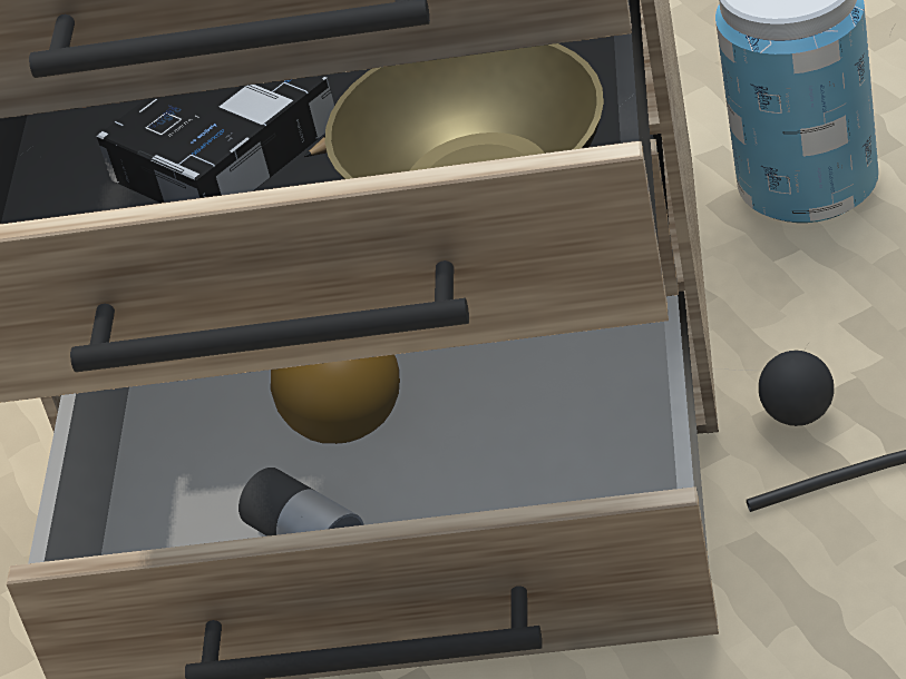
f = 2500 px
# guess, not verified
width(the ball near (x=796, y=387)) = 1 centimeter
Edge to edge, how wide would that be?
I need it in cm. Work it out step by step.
Depth ≈ 130.7 cm
Opposite edges: (758, 388), (834, 388)
Size in the image = 834 - 758 = 76 px
Actual size = depth * size in the image / focal length = 130.7 * 76 / 2500 = 4.0 cm
